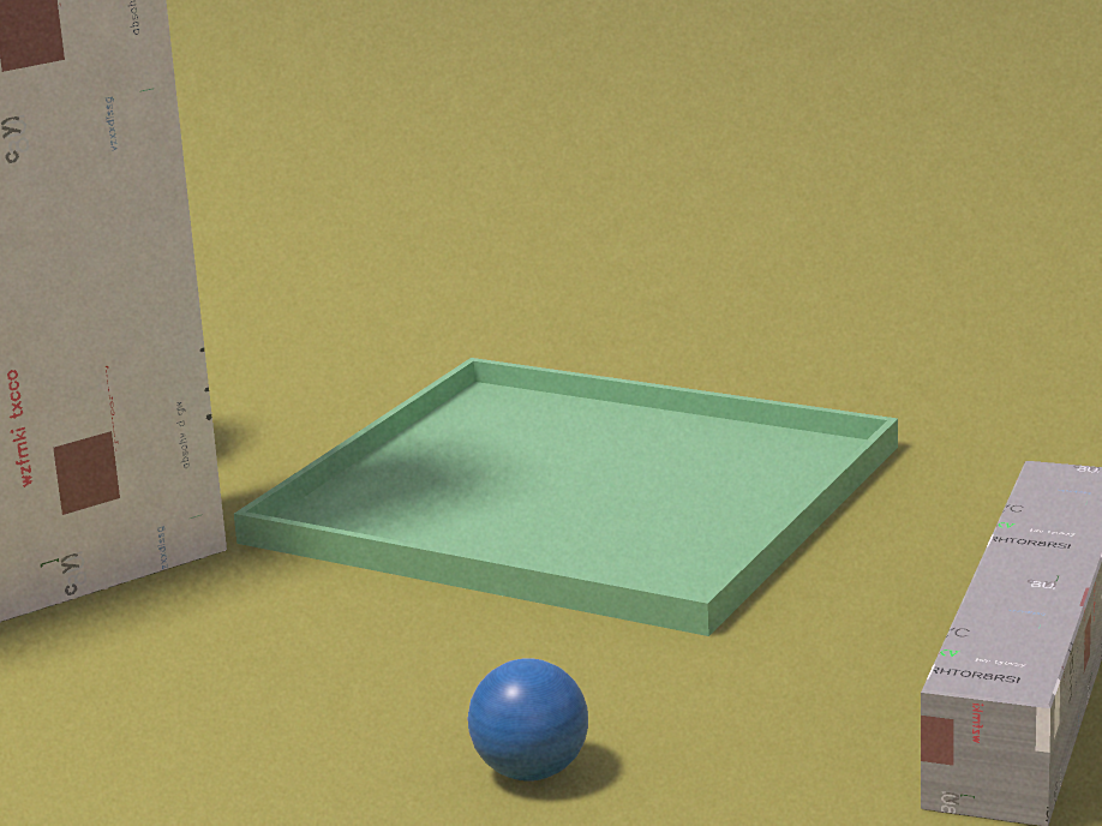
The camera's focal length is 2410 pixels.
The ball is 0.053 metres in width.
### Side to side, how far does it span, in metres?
The width of the ball is 0.053 metres.

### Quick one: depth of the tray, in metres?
The distance from the camera to the tray is 1.384 metres.

